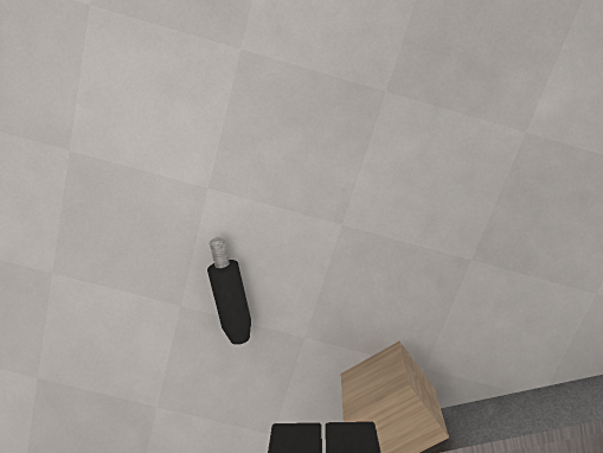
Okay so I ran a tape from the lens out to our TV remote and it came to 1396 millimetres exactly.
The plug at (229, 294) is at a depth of 214 millimetres.
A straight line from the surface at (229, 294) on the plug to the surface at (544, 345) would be 125 millimetres long.
